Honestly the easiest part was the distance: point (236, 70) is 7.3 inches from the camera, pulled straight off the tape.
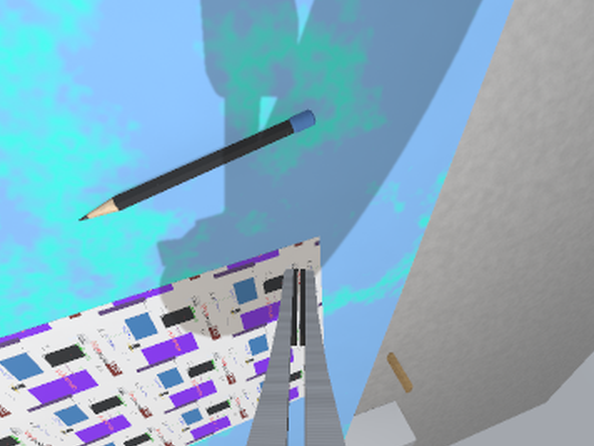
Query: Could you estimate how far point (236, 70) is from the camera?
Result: It's 7.3 inches.
